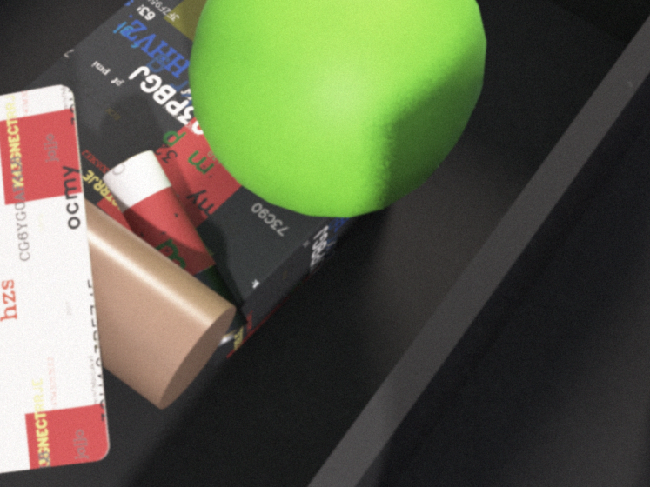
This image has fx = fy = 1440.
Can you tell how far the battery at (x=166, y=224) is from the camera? approximately 35.5 cm
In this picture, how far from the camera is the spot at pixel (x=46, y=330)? approximately 32.4 cm
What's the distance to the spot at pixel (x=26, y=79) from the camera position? approximately 43.3 cm
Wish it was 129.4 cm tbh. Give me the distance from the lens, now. approximately 43.3 cm
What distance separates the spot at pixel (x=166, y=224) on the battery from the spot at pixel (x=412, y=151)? approximately 6.4 cm
